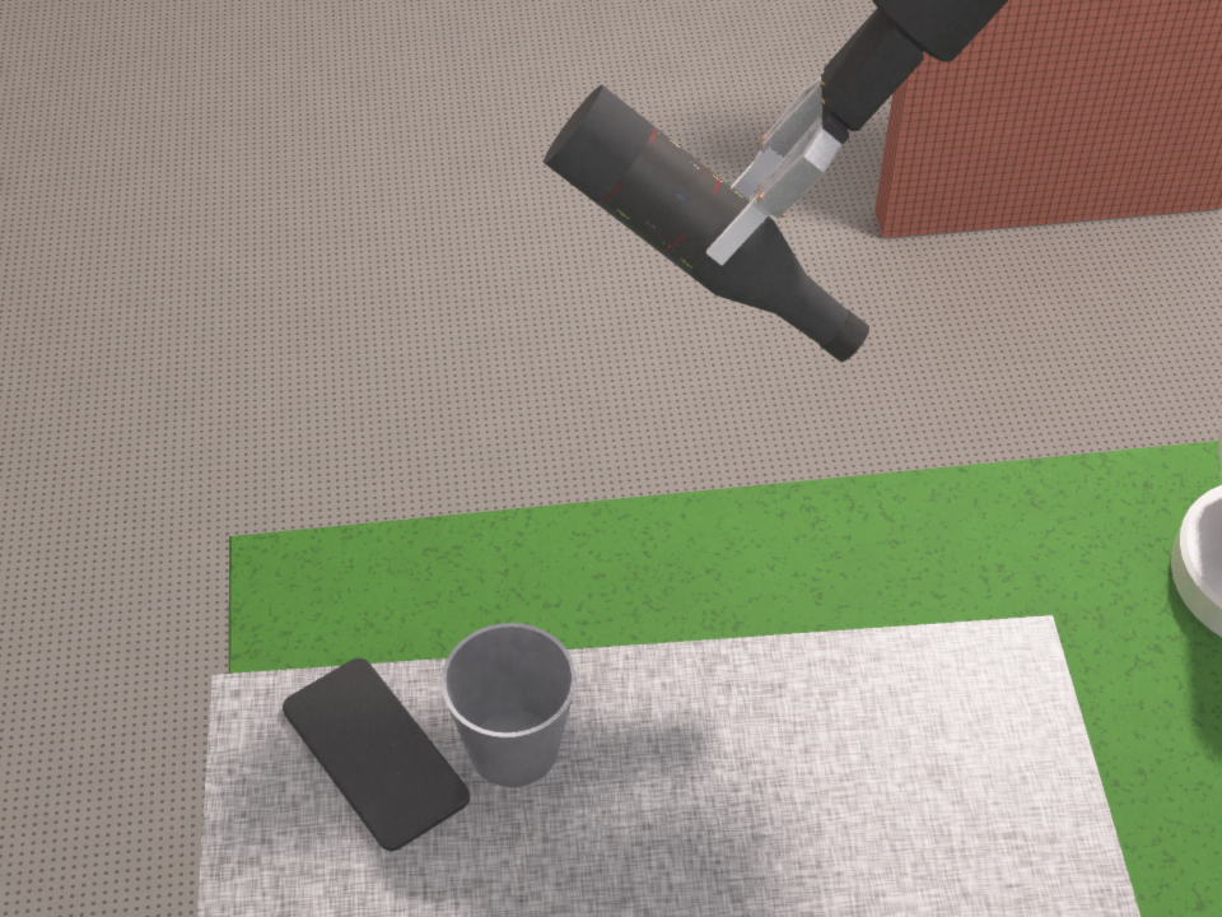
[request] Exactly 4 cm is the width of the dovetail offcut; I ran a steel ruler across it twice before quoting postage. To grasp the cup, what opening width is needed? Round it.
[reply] Approx. 9 cm.
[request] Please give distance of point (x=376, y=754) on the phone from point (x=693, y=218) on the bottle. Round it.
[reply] Approx. 42 cm.
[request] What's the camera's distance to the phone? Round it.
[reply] Approx. 124 cm.
